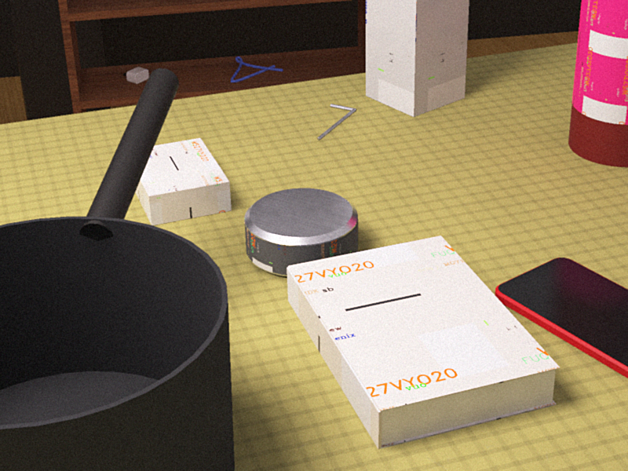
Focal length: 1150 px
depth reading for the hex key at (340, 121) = 108cm
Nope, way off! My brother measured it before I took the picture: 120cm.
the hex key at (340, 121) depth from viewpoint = 120cm
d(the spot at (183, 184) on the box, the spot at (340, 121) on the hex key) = 24cm
